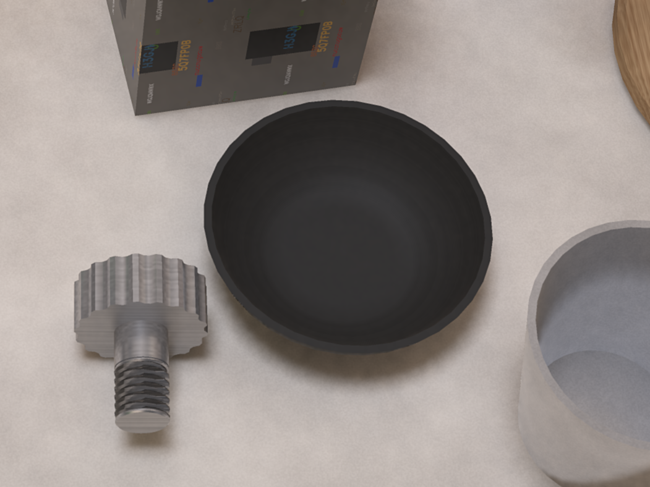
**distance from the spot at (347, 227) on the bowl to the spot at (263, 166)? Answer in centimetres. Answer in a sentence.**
The 3D distance between the spot at (347, 227) on the bowl and the spot at (263, 166) comes to 4 cm.

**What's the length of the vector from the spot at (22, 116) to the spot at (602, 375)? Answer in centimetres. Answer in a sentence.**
Measured point to point, the spot at (22, 116) and the spot at (602, 375) are 25 cm apart.

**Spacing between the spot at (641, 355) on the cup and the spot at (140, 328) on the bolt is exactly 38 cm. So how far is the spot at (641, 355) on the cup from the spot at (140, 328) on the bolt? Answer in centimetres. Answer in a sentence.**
The spot at (641, 355) on the cup and the spot at (140, 328) on the bolt are 38 cm apart.

